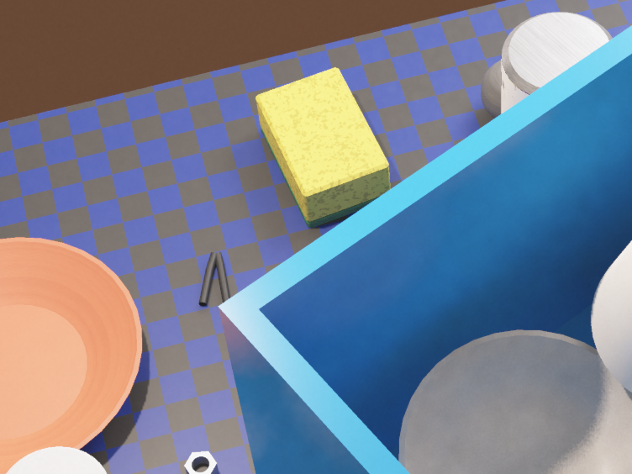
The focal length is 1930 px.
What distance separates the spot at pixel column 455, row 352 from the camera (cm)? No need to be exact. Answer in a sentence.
It's 101 cm away.
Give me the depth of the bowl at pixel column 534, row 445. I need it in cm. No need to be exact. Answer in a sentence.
I'd estimate 102 cm.
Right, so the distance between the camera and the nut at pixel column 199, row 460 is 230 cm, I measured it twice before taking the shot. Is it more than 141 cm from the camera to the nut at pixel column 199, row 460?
Yep
